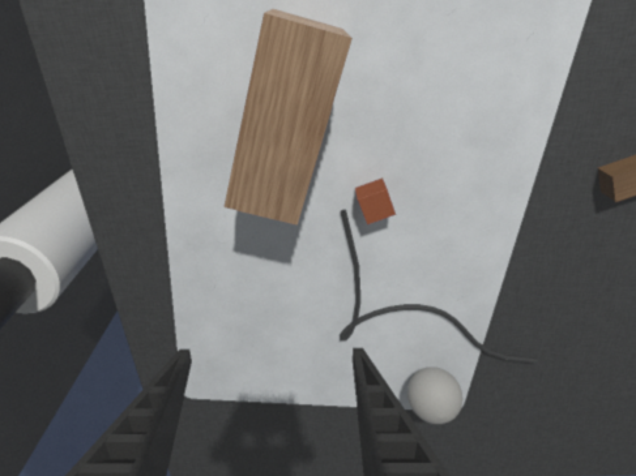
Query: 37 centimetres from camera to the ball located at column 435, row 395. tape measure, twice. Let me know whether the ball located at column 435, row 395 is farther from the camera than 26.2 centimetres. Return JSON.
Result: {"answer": true}
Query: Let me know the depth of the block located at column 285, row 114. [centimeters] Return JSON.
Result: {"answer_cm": 22.5}
